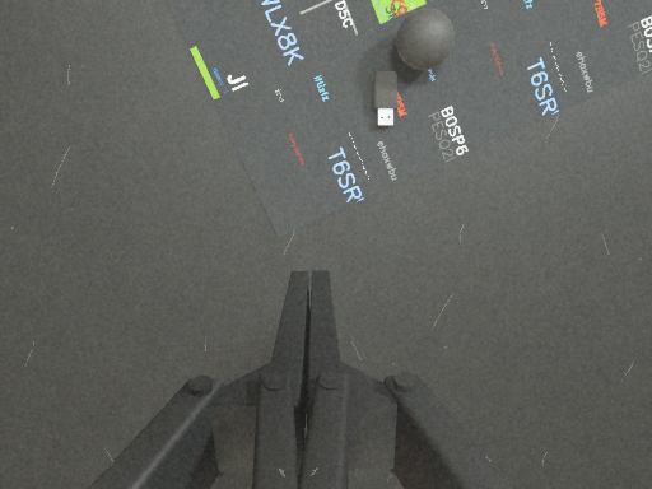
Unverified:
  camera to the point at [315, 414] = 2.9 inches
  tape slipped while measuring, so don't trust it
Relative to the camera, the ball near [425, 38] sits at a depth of 12.3 inches.
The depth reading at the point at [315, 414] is 3.4 inches.
